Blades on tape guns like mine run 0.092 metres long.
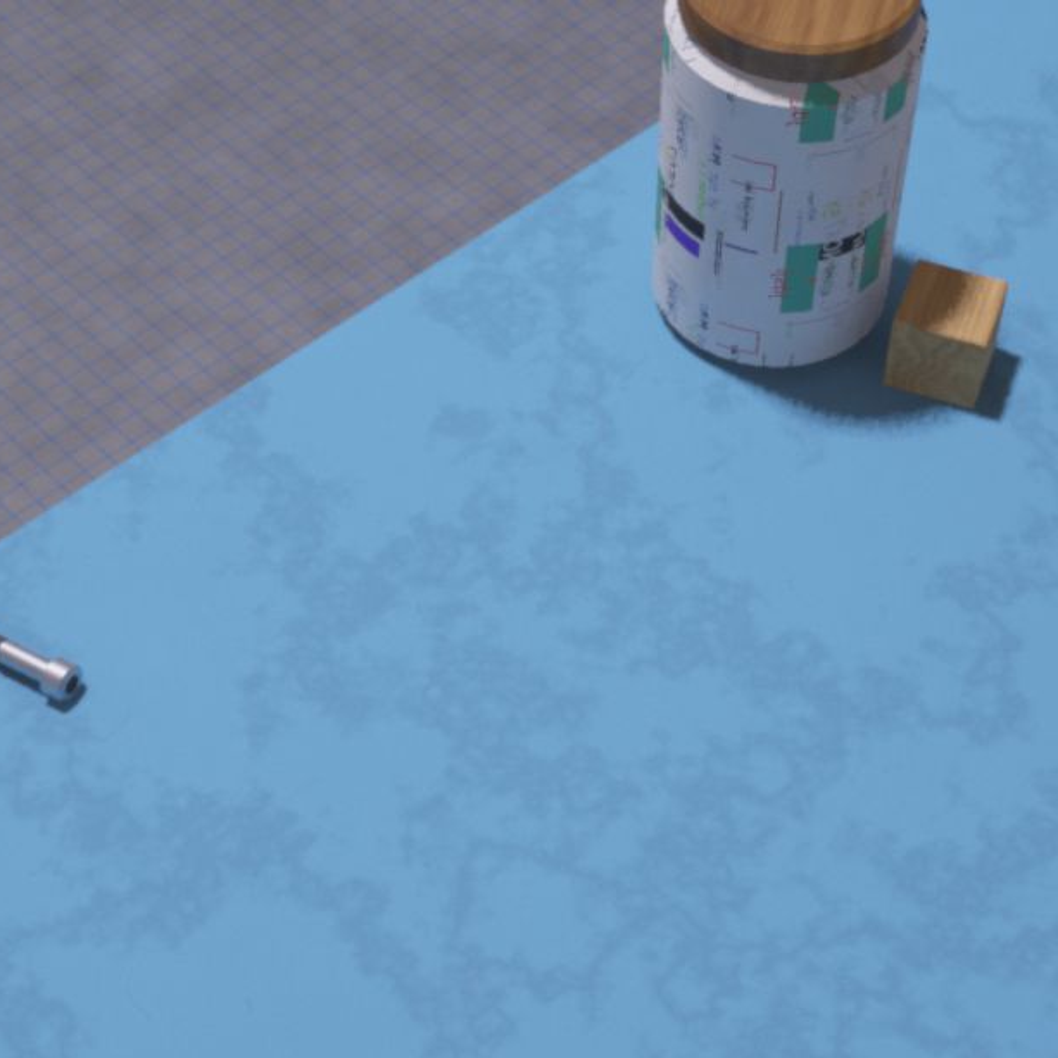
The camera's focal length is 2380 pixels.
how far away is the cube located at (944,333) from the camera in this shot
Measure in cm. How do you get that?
True span ≈ 3.5 cm
Opposite edges: (895, 320), (995, 346)
Apparent span = √((995 − 895)² + (346 − 320)²) = 103 px
Depth = focal length × true span ÷ apparent span = 2380 × 3.5 ÷ 103 = 80.9 cm
